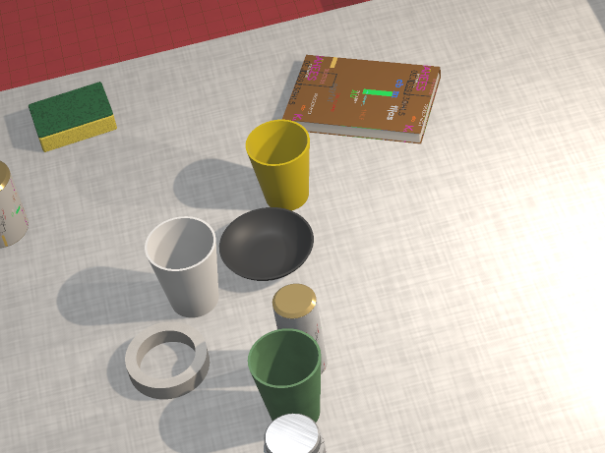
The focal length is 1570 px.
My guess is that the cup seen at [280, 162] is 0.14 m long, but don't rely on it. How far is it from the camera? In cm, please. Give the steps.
Real size ≈ 11.7 cm
Edges: (277, 120), (277, 206)
Size in the image = 206 - 120 = 86 px
Distance = focal length * real size / size in the image = 1570 * 11.7 / 86 = 213.6 cm
